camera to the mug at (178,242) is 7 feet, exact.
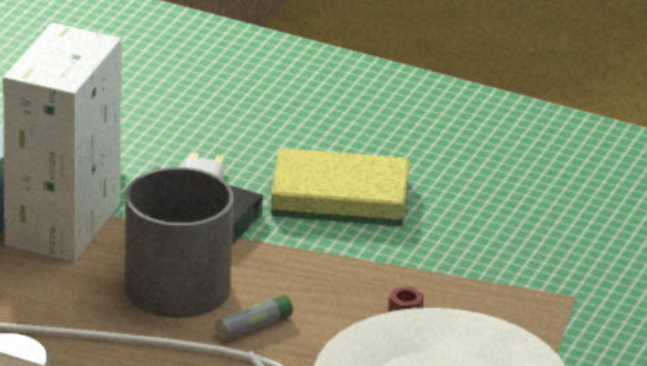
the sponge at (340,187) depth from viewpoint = 7 feet
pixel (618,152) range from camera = 8 feet
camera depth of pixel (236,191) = 7 feet
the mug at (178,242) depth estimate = 7 feet
